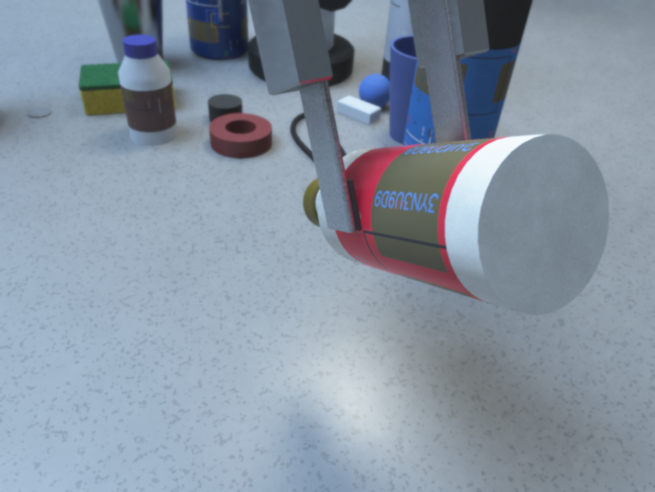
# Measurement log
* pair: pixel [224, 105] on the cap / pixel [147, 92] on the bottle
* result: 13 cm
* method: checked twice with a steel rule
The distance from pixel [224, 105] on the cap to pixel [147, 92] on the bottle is 13 cm.
